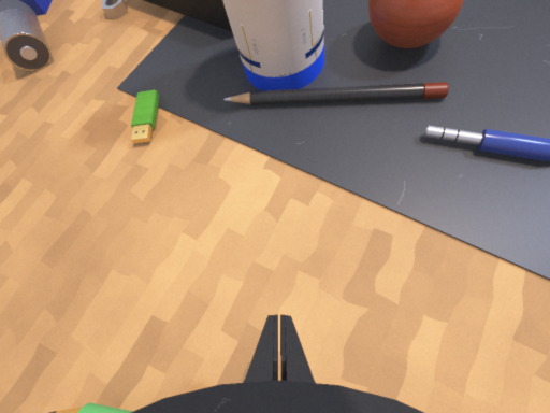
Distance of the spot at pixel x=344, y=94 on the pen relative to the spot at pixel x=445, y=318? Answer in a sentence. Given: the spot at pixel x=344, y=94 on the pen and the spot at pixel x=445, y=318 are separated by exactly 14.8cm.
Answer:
The spot at pixel x=344, y=94 on the pen and the spot at pixel x=445, y=318 are 14.8cm apart.
